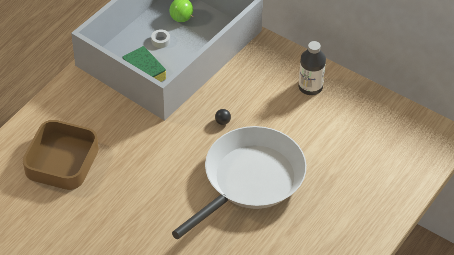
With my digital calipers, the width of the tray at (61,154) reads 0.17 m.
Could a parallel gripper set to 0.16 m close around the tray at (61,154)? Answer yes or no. No
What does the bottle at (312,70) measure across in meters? 0.07 m
